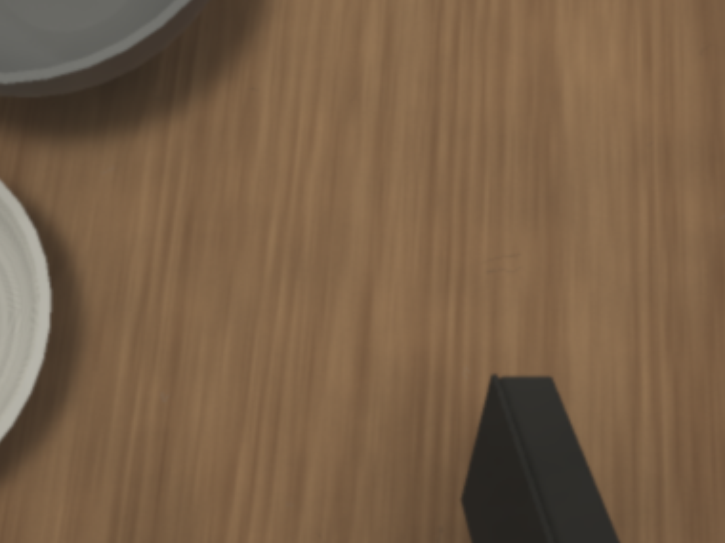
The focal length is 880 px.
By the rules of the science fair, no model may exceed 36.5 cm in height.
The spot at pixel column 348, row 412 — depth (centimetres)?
25.7 cm

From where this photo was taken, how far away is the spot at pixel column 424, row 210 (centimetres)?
27 cm

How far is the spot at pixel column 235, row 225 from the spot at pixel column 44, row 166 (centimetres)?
6.5 cm

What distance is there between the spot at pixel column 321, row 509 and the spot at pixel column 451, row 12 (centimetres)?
15.9 cm

